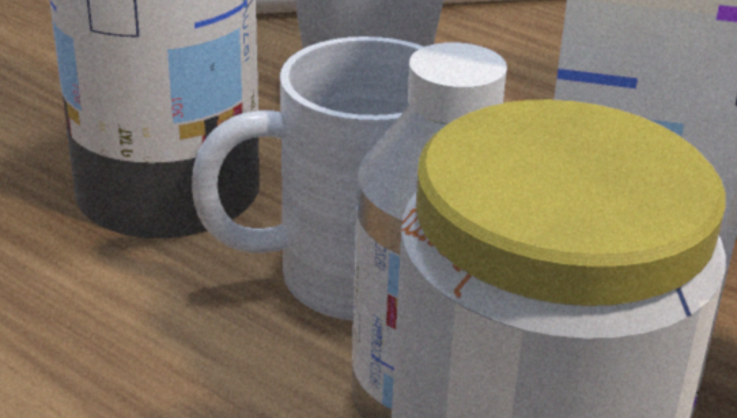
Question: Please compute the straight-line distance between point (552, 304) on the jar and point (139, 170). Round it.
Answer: 10 in.

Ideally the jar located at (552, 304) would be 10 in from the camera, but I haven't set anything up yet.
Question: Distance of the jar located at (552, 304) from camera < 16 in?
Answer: Yes.

